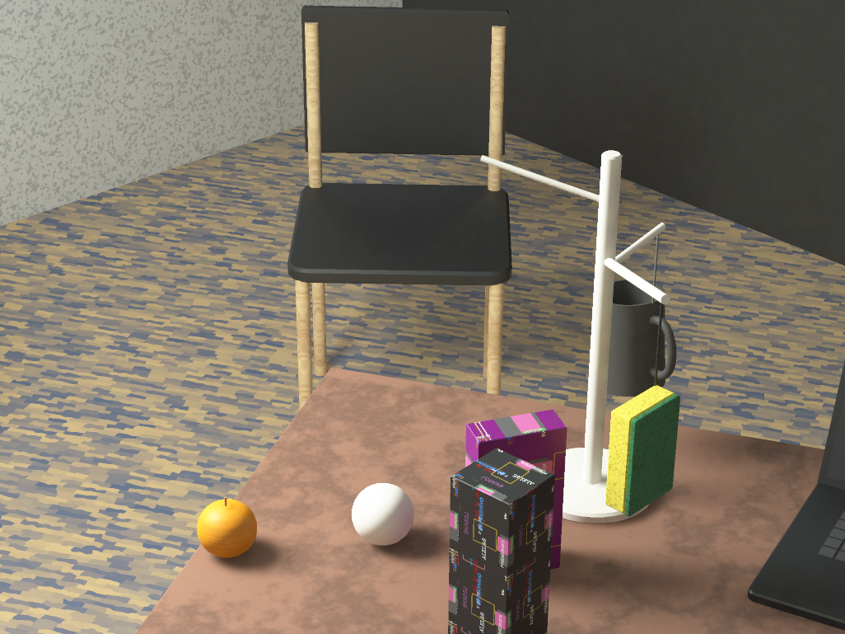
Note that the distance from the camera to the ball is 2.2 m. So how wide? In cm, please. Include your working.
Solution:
Distance from the camera ≈ 220.0 cm (from the question)
Opposite edges: (352, 514), (413, 514)
Apparent size = 413 − 352 = 61 px
Focal length ≈ 1820 px
Physical size = distance from the camera × apparent size ÷ focal length = 220.0 × 61 ÷ 1820 = 7.4 cm
